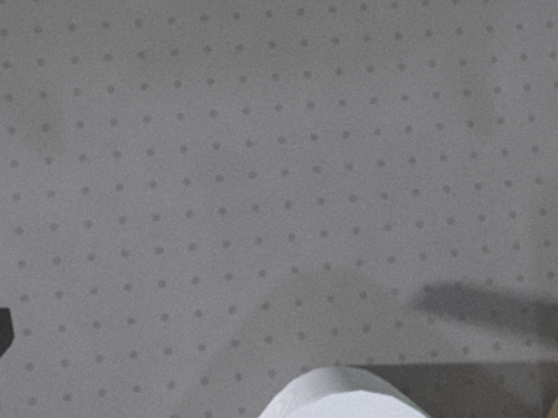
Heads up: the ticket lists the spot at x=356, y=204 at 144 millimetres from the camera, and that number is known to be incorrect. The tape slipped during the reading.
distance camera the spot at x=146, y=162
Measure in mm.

Roughly 149 millimetres.

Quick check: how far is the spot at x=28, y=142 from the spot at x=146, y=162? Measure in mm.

Roughly 29 millimetres.

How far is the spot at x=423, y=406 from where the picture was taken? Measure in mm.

Roughly 146 millimetres.

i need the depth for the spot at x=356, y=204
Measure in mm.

Roughly 150 millimetres.

